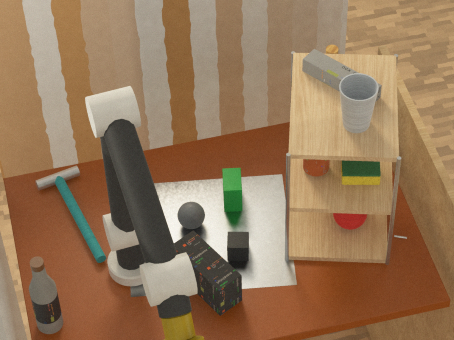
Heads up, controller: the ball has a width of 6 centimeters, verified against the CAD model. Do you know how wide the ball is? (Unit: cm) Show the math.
Physical size = 6.0 cm (as stated)
Answer: 6.0 cm
